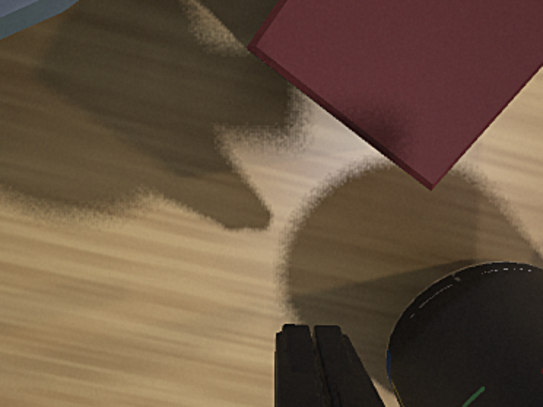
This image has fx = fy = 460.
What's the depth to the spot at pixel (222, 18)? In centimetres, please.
12.2 cm
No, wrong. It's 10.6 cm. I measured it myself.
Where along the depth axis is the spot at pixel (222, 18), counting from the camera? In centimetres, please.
10.6 cm
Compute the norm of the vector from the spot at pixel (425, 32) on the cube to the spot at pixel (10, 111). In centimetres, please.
9.5 cm
